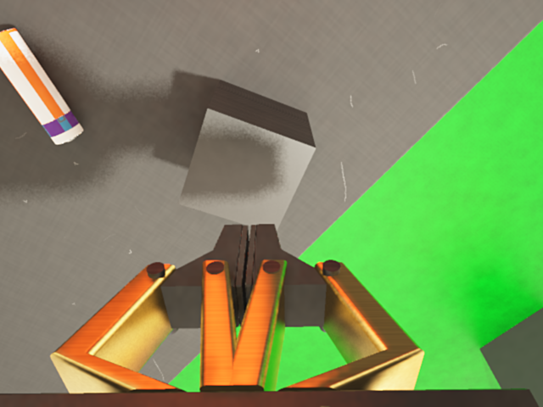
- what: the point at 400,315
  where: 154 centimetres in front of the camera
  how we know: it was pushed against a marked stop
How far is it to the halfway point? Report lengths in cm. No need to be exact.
Going by the figure you gave, it's 77 centimetres.
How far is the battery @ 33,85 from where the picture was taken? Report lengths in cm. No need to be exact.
18 centimetres.
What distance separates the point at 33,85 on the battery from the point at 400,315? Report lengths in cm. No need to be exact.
It comes to 157 centimetres.
